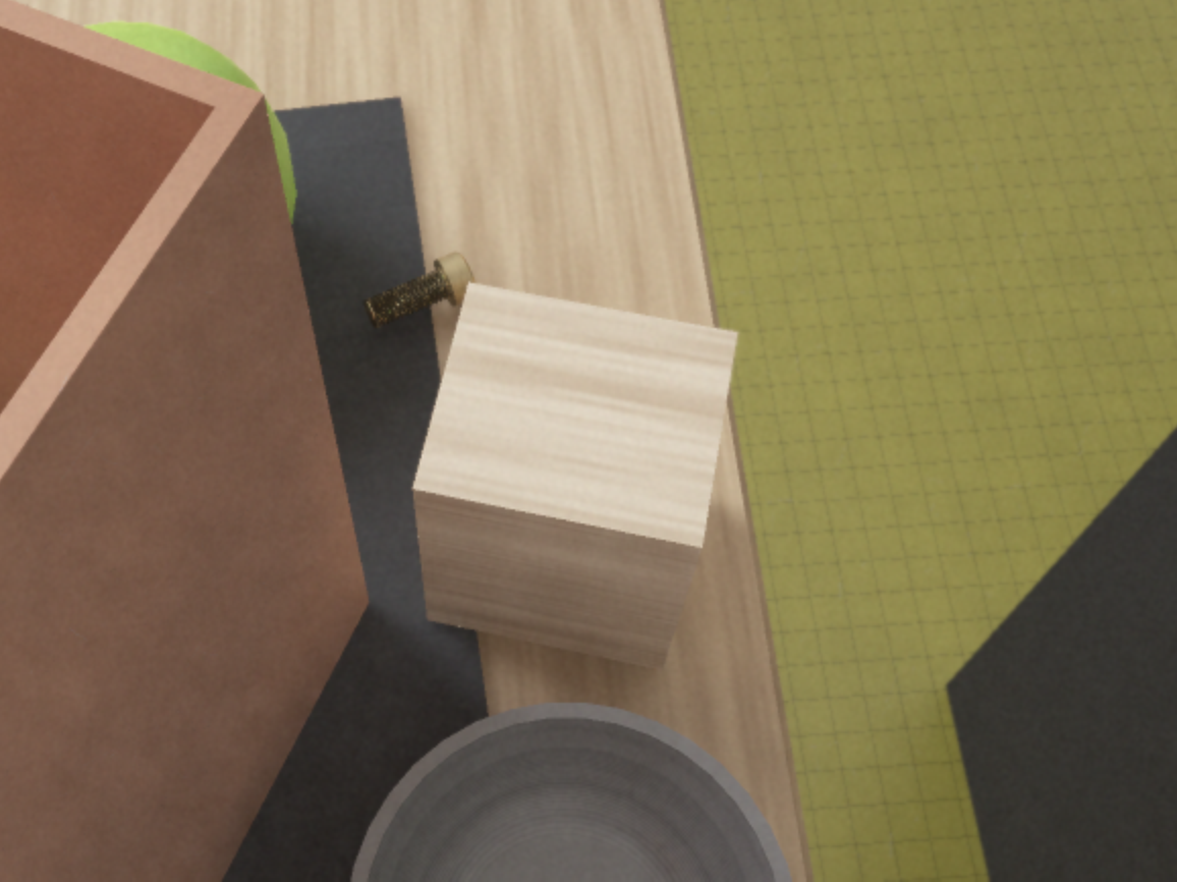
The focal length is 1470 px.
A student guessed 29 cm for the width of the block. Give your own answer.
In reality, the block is 5.1 cm wide.
